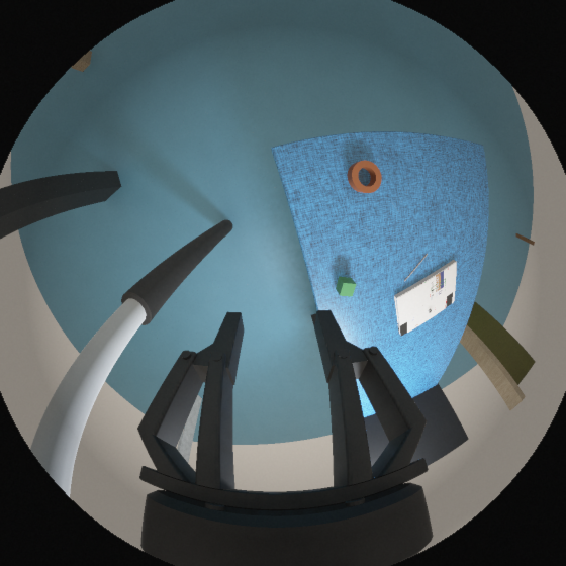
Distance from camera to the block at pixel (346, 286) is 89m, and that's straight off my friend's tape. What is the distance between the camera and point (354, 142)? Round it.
It's 0.22m away.

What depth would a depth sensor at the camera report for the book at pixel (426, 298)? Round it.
It's about 0.36m away.

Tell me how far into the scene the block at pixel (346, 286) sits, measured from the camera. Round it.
That 89m doesn't fit this picture. I'd estimate 0.31m.

